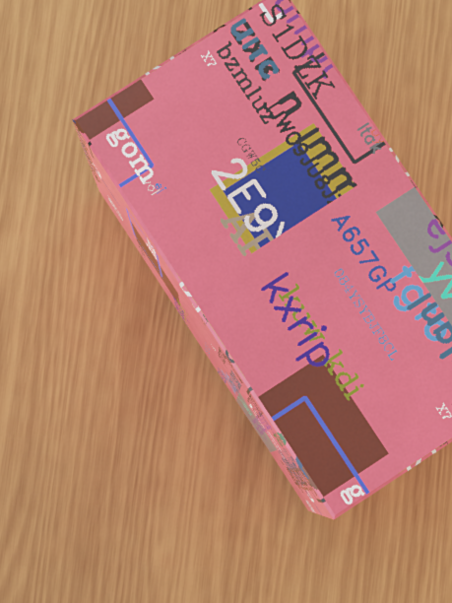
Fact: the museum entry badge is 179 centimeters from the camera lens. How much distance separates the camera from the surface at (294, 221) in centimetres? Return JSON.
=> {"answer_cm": 30.6}
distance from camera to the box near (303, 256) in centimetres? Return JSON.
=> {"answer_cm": 30.4}
